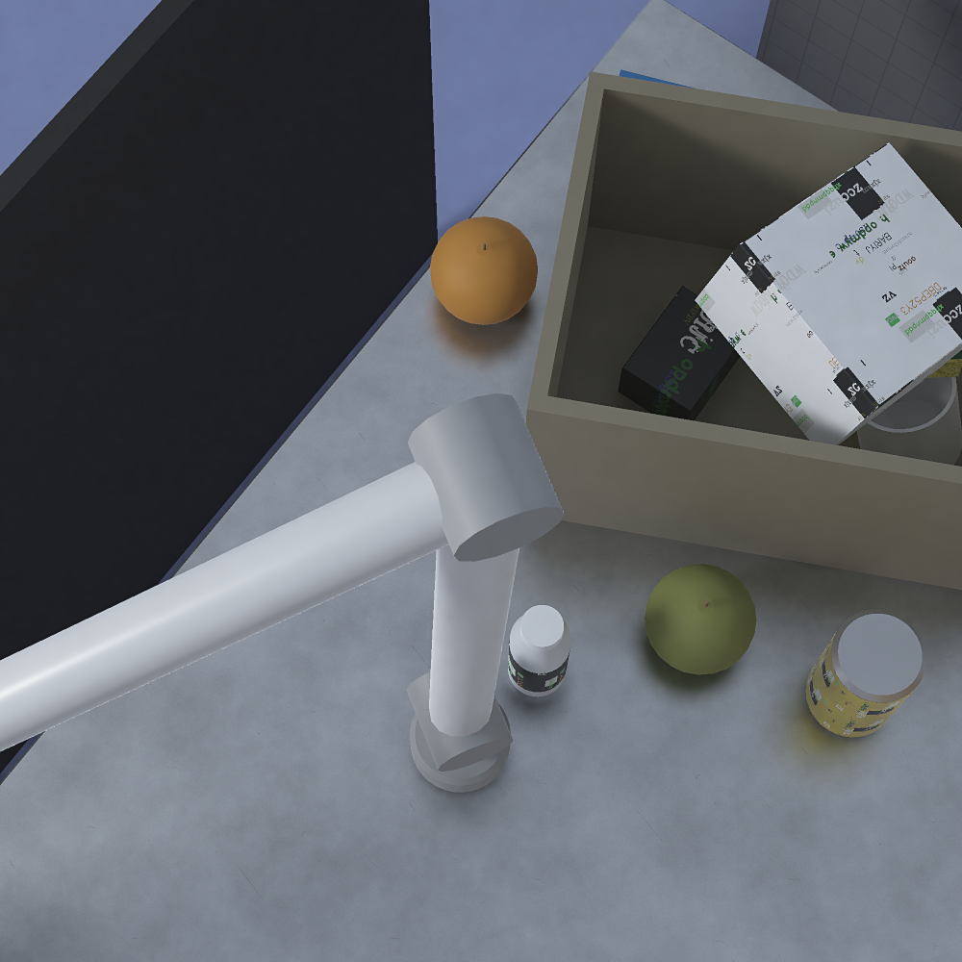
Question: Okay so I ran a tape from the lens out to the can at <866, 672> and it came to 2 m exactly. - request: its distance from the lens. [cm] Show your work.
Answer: Depth = 200.0 cm (given)
No estimate is needed, so the answer is 200.0 cm.
